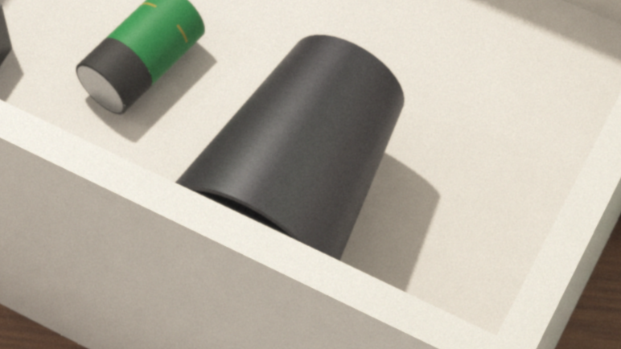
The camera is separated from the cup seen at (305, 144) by 668 mm.
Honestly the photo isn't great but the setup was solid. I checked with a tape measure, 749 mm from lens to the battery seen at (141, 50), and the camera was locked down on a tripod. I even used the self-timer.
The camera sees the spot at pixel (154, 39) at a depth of 753 mm.
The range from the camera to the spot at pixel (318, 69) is 694 mm.
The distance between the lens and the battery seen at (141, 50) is 749 mm.
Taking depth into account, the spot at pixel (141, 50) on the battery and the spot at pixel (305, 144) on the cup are 123 mm apart.
